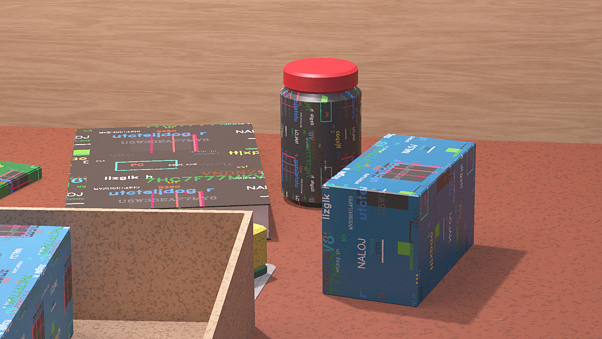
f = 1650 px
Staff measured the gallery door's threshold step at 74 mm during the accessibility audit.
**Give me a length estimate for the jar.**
114 mm.

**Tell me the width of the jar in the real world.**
60 mm.

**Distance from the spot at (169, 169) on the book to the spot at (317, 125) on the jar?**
121 mm.

